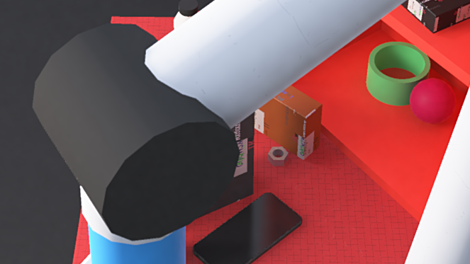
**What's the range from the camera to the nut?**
Approximately 155 cm.

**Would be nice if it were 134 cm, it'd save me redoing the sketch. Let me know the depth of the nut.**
Approximately 155 cm.

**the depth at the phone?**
Approximately 143 cm.

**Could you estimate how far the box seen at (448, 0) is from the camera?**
Approximately 129 cm.

